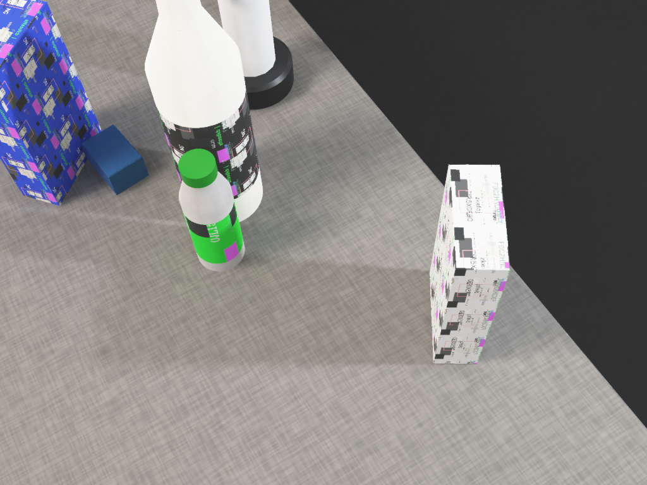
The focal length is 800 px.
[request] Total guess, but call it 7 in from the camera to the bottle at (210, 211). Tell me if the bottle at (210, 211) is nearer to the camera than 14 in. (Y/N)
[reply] N
